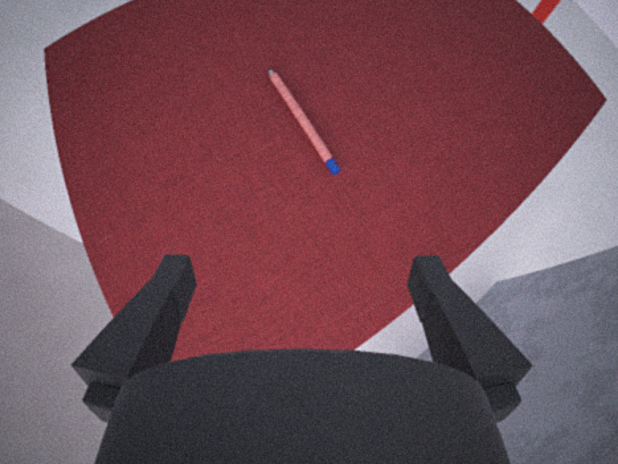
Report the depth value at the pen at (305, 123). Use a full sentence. The distance from the camera to the pen at (305, 123) is 27.8 cm.
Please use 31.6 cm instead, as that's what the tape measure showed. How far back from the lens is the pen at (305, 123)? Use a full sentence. Along the camera's viewing axis, the pen at (305, 123) is 31.6 cm out.
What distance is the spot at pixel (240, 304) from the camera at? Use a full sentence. Measured from the camera, the spot at pixel (240, 304) is 27 cm away.
